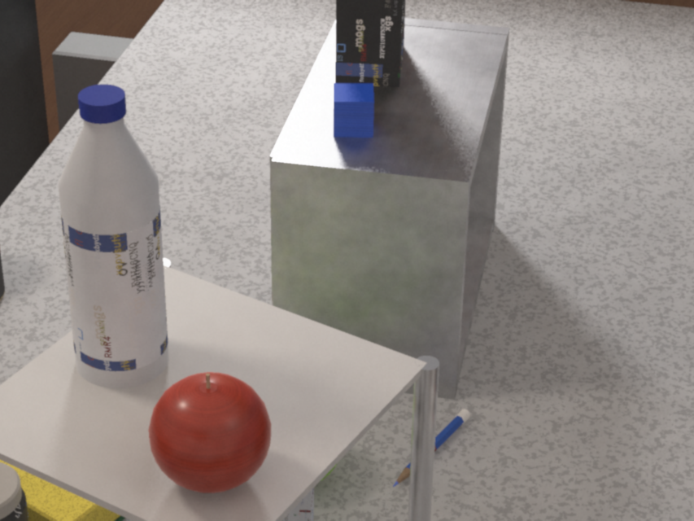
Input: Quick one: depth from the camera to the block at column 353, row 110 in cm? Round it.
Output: About 144 centimeters
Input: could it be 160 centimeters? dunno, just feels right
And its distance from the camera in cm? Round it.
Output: About 144 centimeters
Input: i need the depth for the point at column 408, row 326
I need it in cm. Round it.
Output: About 149 centimeters
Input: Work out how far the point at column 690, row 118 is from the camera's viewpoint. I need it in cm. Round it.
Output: About 200 centimeters
